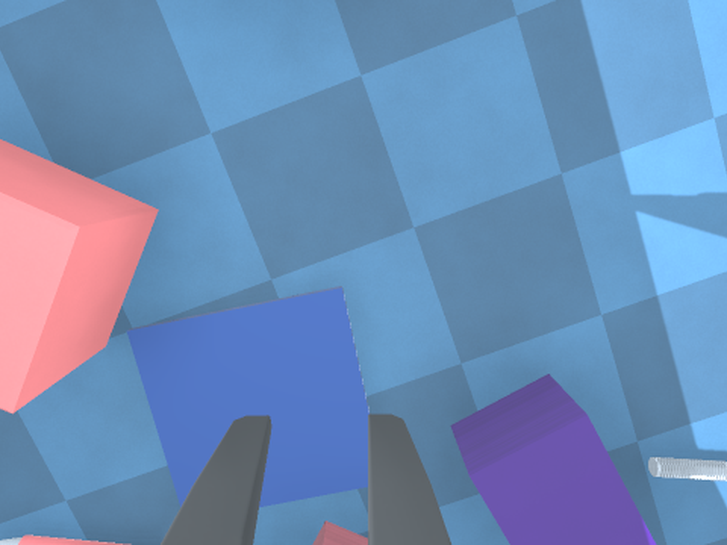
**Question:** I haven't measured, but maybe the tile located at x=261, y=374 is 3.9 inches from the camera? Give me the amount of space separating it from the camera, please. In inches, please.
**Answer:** roughly 8.2 inches

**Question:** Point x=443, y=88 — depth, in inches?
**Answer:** roughly 7.6 inches

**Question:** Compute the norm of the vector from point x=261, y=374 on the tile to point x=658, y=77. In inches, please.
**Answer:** roughly 7.4 inches

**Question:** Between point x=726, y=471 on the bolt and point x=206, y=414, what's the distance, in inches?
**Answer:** roughly 8.4 inches

